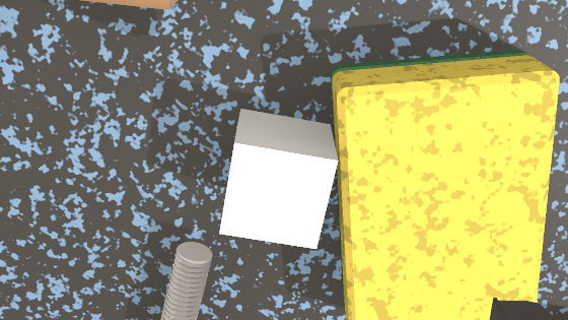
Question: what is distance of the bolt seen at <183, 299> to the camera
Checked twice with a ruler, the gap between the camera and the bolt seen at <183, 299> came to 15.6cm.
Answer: 15.6cm.

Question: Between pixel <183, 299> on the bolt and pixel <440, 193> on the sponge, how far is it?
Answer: About 7.1cm.

